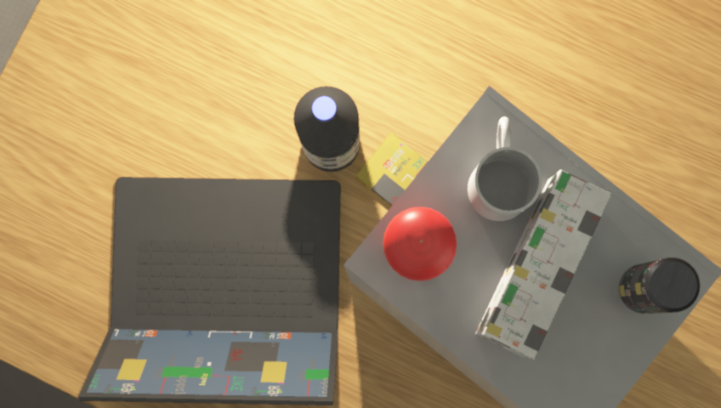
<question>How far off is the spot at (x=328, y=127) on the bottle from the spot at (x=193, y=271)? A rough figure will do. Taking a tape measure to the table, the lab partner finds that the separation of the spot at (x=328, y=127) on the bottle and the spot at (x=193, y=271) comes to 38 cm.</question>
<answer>38 cm</answer>
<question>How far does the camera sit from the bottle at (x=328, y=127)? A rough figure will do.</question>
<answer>about 162 cm</answer>
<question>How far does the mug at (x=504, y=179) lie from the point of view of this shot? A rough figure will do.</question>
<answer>about 133 cm</answer>
